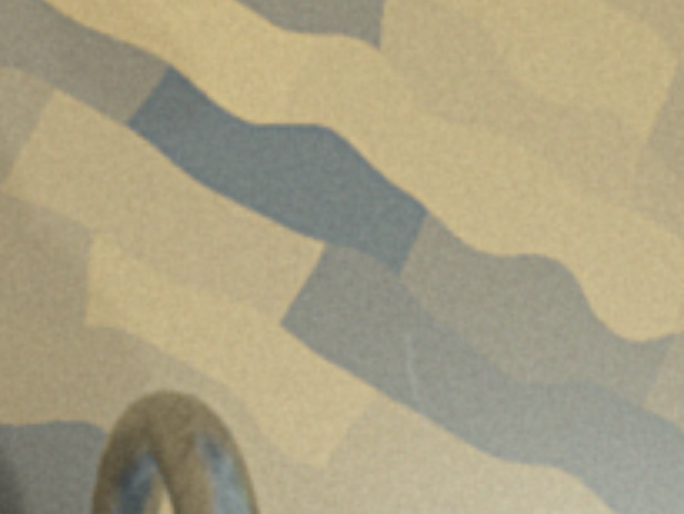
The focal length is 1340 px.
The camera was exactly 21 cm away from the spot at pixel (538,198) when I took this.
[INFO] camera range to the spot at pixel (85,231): 17.9 cm
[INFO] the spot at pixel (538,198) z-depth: 21 cm
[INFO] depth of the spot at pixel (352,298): 19.4 cm
